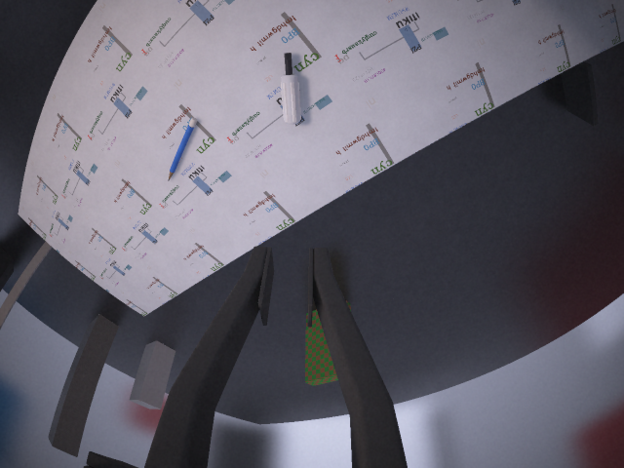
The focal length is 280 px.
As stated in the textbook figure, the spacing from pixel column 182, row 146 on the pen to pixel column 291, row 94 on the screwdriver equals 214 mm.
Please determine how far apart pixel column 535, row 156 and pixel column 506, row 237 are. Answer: 596 mm.
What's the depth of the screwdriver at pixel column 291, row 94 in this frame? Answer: 369 mm.
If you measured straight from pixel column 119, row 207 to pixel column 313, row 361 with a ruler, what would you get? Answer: 1521 mm.
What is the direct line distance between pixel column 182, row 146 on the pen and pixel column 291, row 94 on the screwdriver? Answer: 214 mm.
